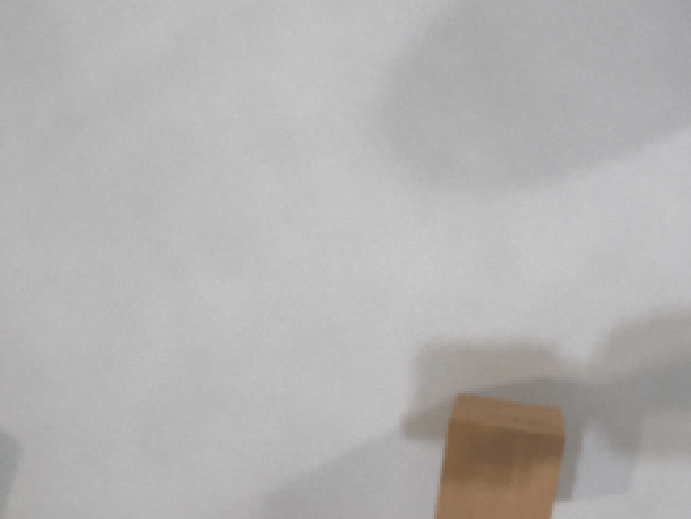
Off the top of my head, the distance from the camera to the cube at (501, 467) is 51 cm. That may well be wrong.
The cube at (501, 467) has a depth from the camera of 19 cm.
